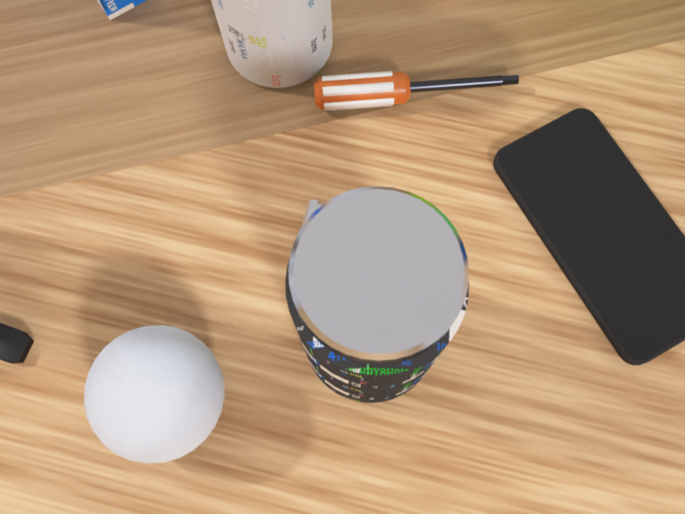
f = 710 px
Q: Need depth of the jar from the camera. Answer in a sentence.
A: That's 25.2 cm.
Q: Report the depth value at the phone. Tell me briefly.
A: Somewhere near 39.7 cm.
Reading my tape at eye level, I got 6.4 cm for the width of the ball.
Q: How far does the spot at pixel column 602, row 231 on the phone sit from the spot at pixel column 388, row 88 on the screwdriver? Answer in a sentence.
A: I get 14.5 cm.
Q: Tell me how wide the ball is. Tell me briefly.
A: 6.4 cm
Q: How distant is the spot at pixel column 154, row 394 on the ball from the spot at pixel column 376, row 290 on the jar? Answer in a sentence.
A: It comes to 12.6 cm.
